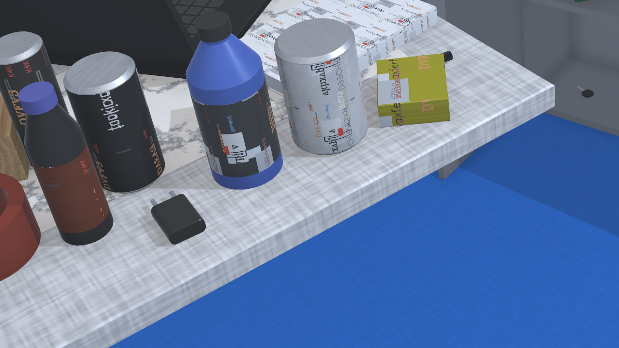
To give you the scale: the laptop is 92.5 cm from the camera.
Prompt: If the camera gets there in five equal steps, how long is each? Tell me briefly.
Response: Going by the figure you gave, it's 18.5 cm.

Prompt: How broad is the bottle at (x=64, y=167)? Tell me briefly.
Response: 4 cm wide.

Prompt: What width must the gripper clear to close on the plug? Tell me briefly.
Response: 3 cm

